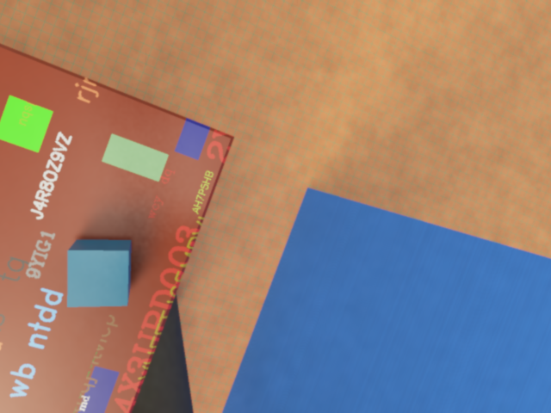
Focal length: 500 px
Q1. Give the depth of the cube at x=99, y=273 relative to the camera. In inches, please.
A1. About 10.3 inches

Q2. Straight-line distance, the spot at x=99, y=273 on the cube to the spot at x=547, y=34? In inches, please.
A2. About 57.3 inches

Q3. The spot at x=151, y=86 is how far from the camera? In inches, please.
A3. About 44.6 inches

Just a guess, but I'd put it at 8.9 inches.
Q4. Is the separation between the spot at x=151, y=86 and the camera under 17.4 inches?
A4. No

